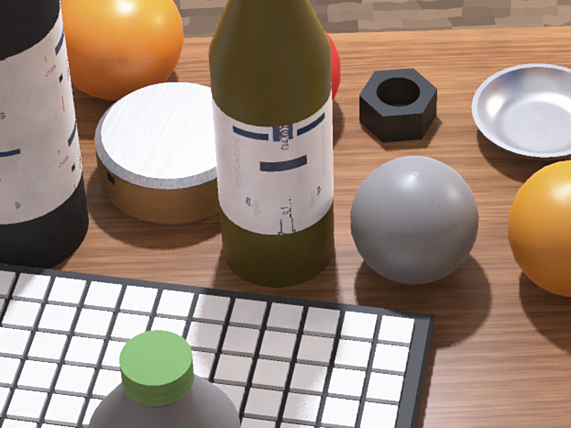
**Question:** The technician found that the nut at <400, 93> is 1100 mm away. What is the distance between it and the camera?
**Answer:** 1100 mm

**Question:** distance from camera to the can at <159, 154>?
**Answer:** 1036 mm

